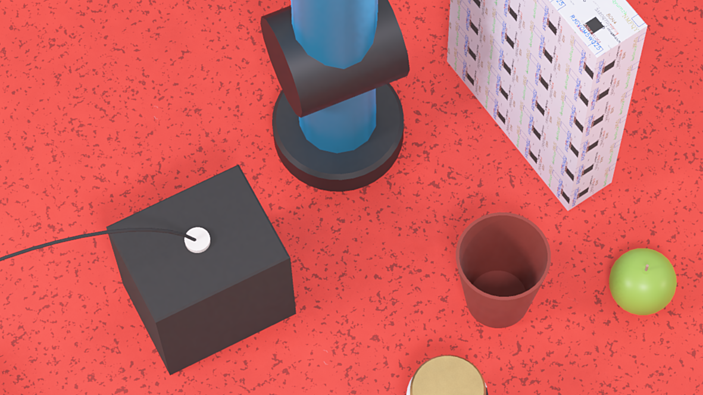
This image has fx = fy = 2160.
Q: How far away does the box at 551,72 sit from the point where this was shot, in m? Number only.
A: 1.86
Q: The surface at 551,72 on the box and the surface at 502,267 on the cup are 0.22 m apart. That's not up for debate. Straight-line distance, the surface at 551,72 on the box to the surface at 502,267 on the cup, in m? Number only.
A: 0.22
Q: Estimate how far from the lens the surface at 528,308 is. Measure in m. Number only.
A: 1.95
